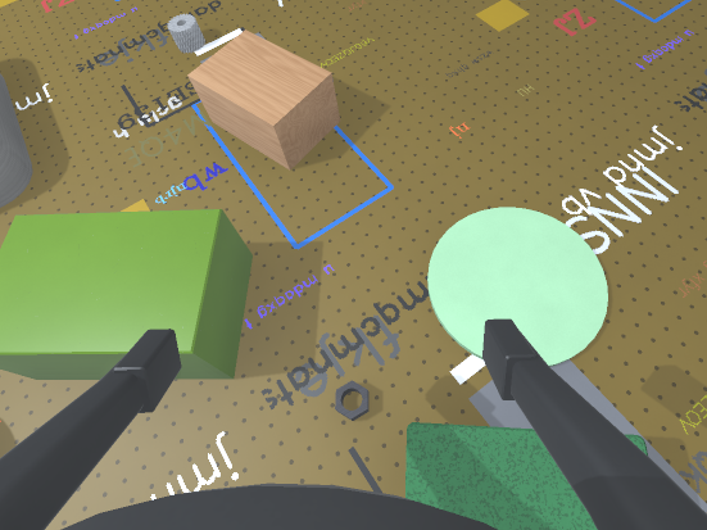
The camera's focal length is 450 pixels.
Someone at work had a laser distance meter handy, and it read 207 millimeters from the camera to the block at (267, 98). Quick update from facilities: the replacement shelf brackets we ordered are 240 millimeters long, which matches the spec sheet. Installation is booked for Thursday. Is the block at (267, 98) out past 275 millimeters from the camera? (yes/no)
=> No
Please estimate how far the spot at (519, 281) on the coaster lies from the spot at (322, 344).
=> I get 85 millimeters.
